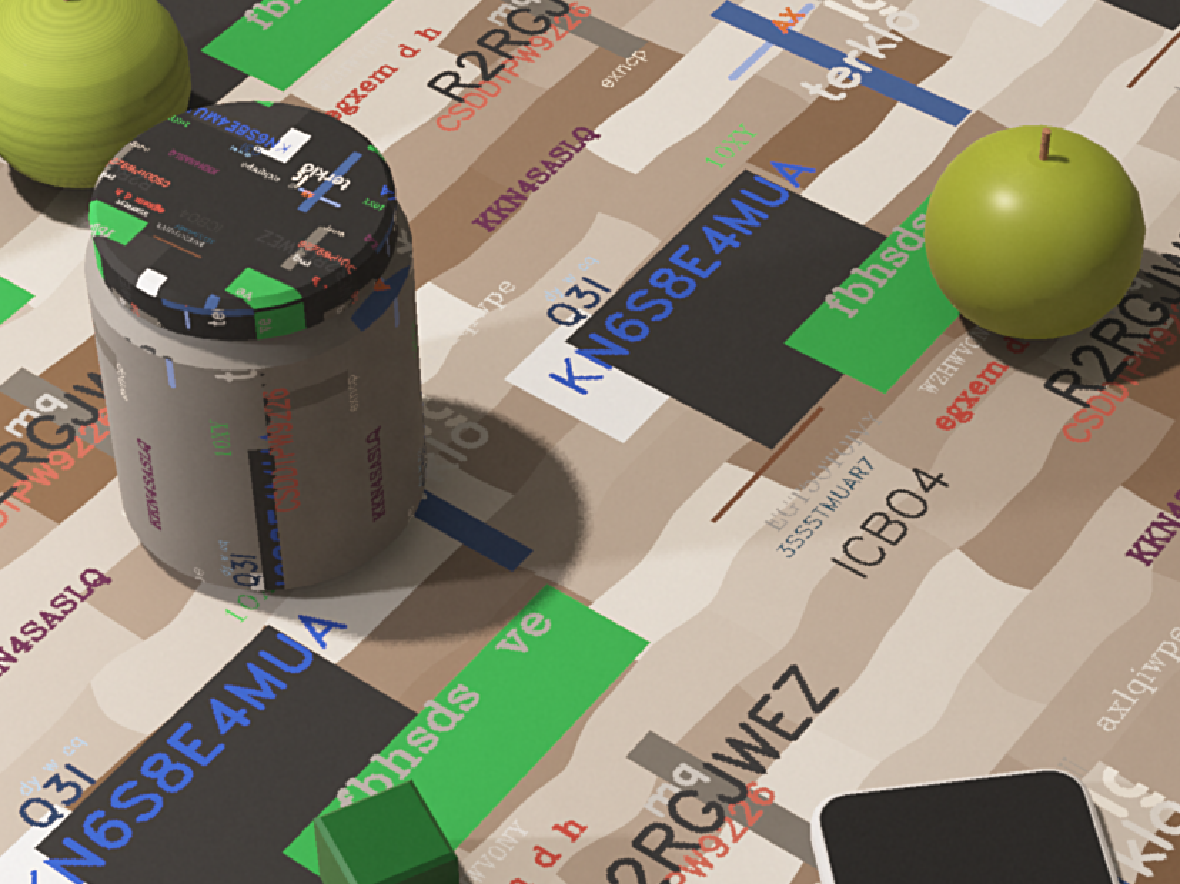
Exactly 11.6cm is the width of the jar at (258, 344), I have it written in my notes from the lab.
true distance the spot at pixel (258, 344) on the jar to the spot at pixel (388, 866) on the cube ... 18.7cm
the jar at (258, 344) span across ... 11.6cm
